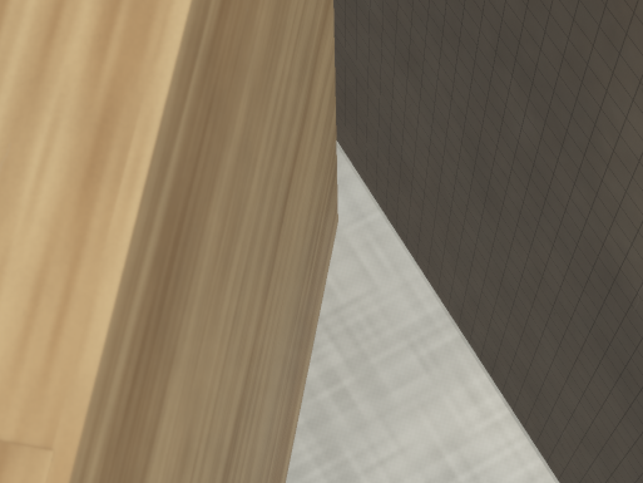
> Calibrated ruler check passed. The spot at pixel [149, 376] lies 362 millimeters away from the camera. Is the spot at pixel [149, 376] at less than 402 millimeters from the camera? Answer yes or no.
Yes
